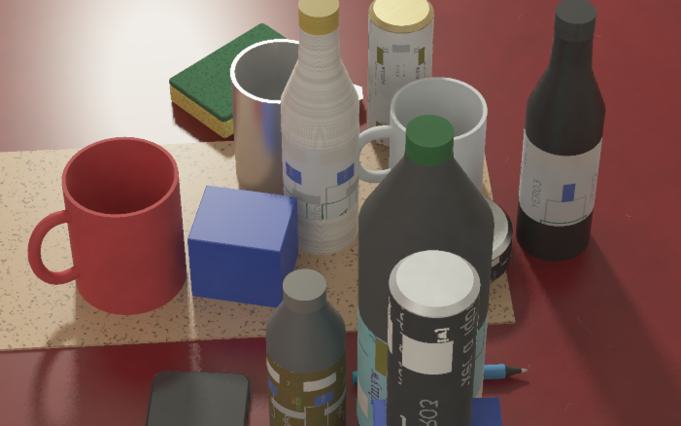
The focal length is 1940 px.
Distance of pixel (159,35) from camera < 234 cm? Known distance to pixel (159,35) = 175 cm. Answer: Yes.
